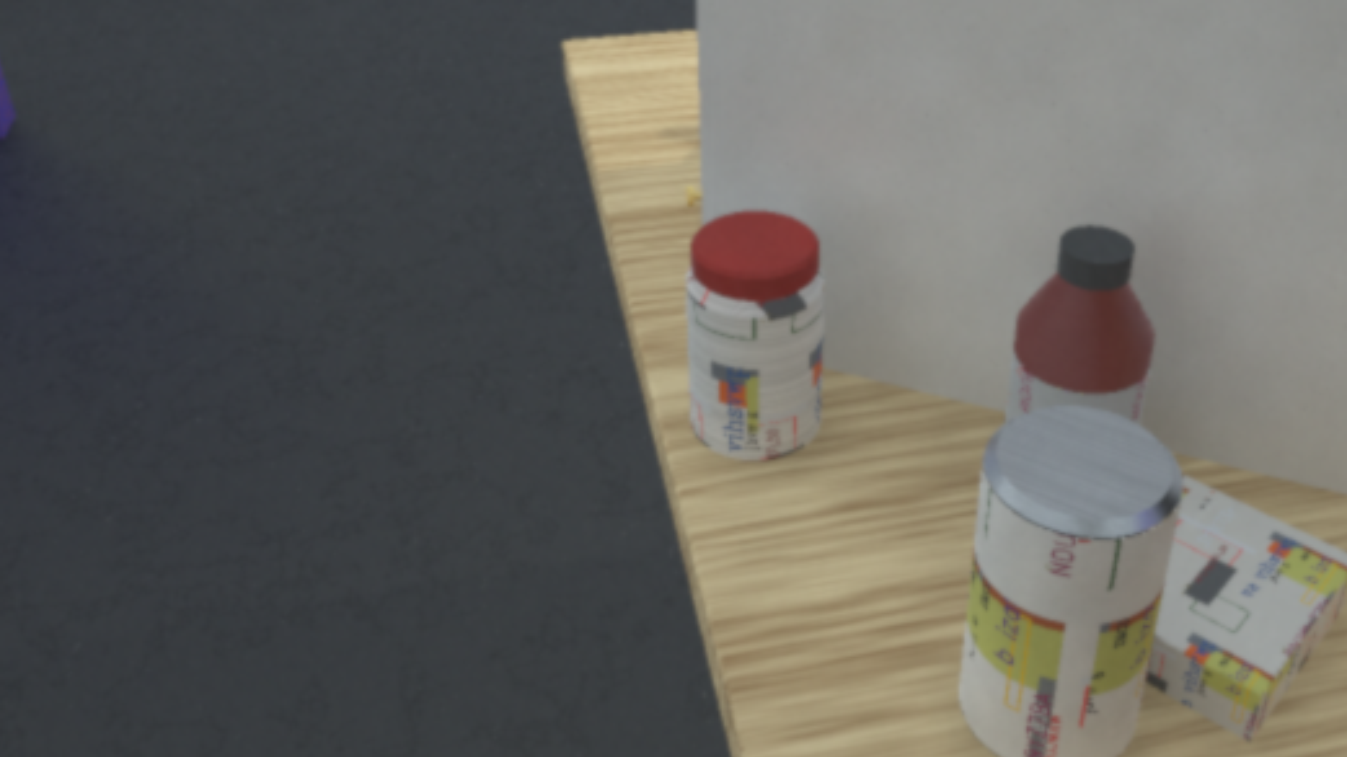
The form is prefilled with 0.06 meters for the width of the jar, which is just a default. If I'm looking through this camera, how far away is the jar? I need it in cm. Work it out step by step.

Actual size ≈ 5.9 cm
Opposite edges: (689, 335), (820, 335)
Size in pixels = 820 - 689 = 131 px
Focal length ≈ 1380 px
Distance from the camera = focal length * actual size / size in pixels = 1380 * 5.9 / 131 = 62.2 cm
